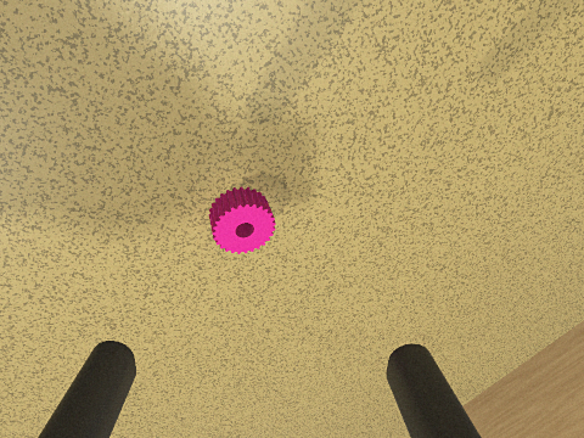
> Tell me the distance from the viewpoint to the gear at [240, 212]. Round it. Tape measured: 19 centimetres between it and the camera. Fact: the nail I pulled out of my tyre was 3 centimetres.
That's 19 centimetres.
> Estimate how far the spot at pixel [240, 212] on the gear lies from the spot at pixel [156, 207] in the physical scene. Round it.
5 centimetres
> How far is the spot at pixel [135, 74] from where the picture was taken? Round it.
15 centimetres from the camera.
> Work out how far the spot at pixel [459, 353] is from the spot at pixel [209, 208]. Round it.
Straight line: 35 centimetres.
